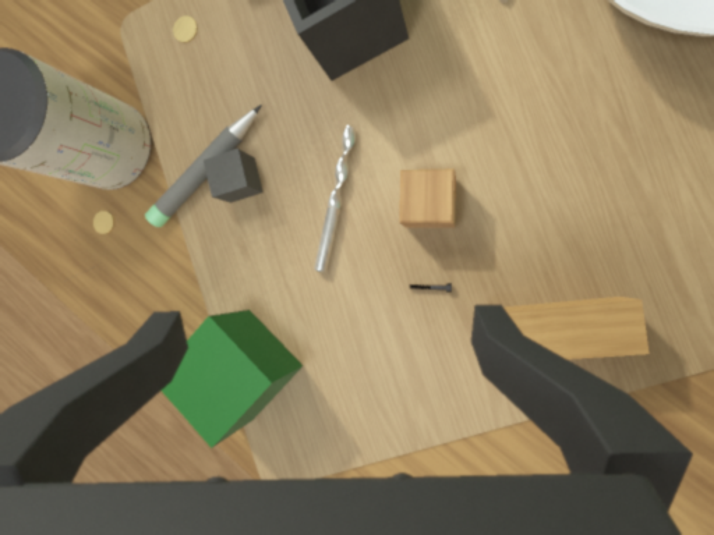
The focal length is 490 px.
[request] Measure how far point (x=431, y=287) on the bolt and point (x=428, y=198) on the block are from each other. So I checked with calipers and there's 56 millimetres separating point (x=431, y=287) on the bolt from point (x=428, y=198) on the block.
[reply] 56 millimetres
